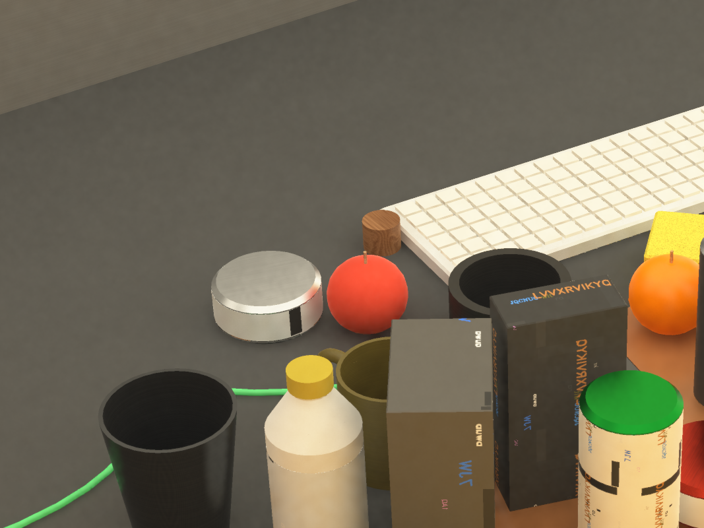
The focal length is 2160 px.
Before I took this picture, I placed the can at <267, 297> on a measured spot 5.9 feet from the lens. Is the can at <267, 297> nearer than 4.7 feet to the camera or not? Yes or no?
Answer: No
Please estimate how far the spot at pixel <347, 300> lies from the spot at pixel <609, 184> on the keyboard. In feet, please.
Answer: Roughly 1 foot
